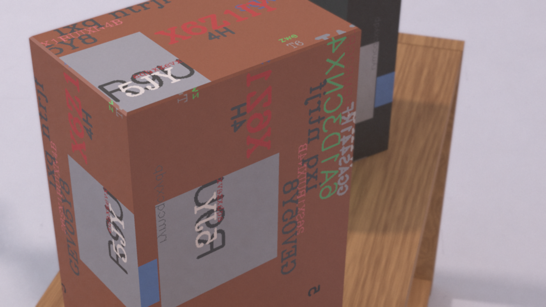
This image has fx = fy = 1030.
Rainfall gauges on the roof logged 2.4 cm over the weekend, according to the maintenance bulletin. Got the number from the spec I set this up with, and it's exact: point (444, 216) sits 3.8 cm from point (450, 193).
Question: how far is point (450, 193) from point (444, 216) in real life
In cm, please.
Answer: 3.8 cm.

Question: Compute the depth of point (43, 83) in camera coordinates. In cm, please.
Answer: Approximately 35.8 cm.

